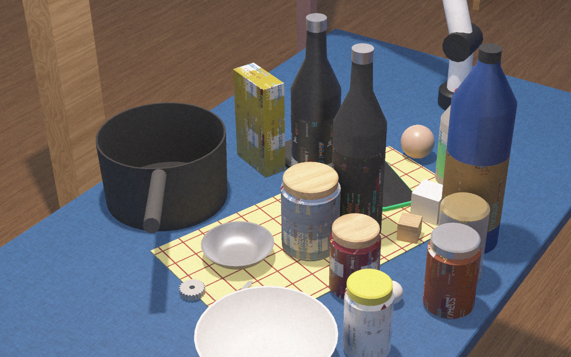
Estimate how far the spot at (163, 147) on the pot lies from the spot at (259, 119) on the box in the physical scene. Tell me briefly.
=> About 7.3 in.
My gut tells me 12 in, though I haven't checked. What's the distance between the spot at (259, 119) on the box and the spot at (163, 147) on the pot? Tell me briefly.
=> Around 7.3 in, point to point.
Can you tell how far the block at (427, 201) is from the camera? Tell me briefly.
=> I'd say 55.1 in.
